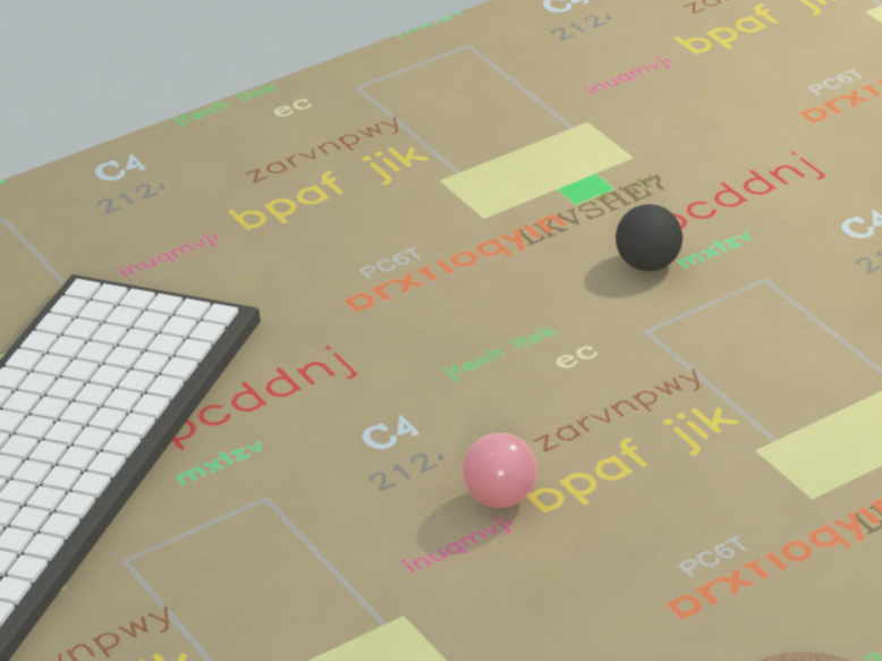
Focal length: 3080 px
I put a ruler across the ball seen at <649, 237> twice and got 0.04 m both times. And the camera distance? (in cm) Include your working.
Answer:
Physical size = 4.0 cm (from the question)
Opposite edges: (616, 237), (681, 237)
Size in the image = 681 - 616 = 65 px
Depth = focal length * physical size / size in the image = 3080 * 4.0 / 65 = 189.5 cm
